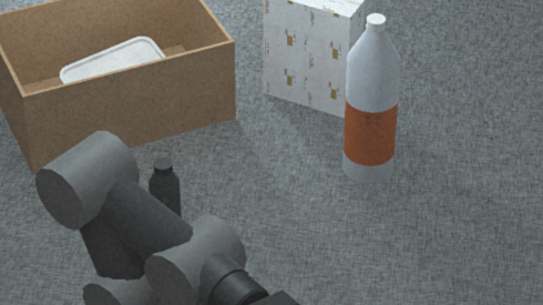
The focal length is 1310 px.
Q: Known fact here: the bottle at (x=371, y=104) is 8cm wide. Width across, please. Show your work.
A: Actual size ~ 8.0 cm (as stated)
No estimate is needed, so the answer is 8.0 cm.
